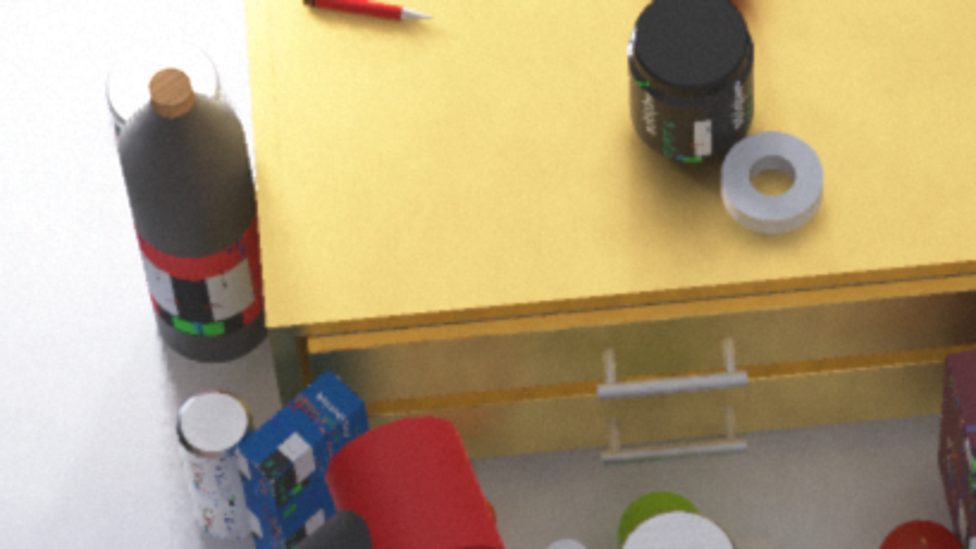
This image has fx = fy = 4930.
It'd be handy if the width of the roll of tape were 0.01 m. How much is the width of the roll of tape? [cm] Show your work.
Distance ≈ 333.0 cm
Edges: (721, 182), (822, 182)
Span in pixels = 822 − 721 = 101 px
Actual span = distance × span in pixels ÷ focal length = 333.0 × 101 ÷ 4930 = 6.8 cm
